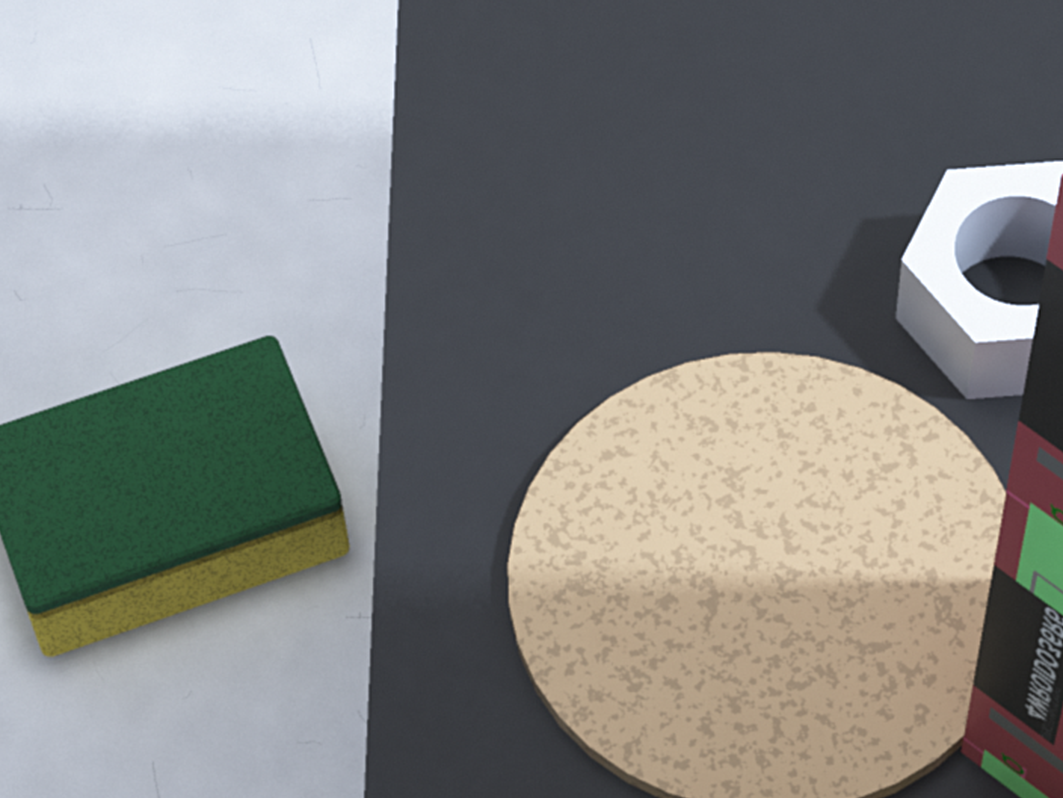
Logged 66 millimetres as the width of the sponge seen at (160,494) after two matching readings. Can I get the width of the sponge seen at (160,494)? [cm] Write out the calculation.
Real span = 6.6 cm (your figure)
Answer: 6.6 cm
